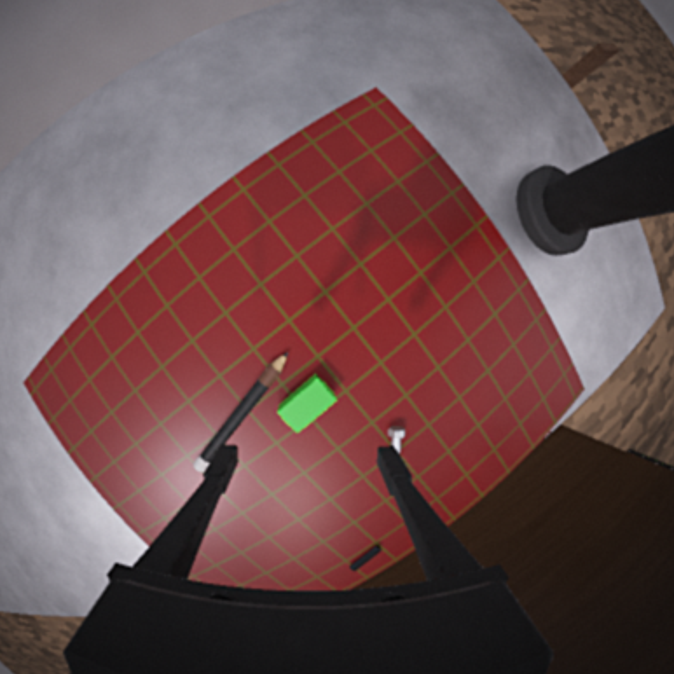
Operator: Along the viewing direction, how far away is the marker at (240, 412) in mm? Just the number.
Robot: 242
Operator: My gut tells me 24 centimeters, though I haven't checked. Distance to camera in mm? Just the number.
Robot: 242
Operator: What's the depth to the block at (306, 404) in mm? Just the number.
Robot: 237
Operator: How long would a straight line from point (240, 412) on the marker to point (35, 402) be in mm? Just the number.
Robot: 225
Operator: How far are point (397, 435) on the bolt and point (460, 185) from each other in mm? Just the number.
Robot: 219
